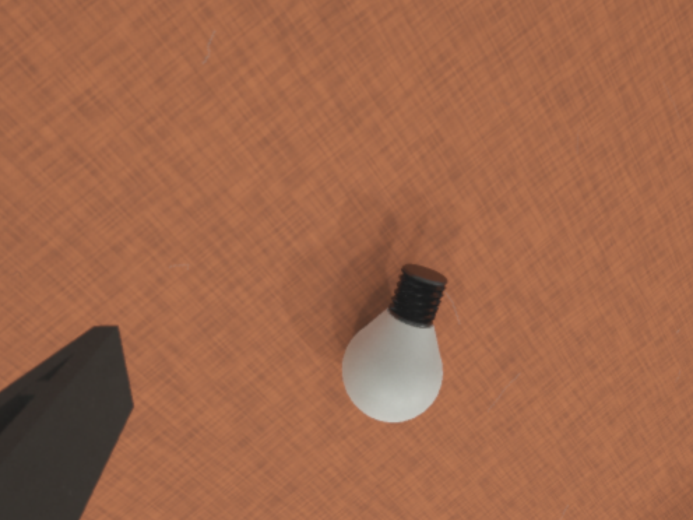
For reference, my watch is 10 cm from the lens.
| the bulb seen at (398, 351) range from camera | 20 cm |
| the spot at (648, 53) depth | 22 cm |
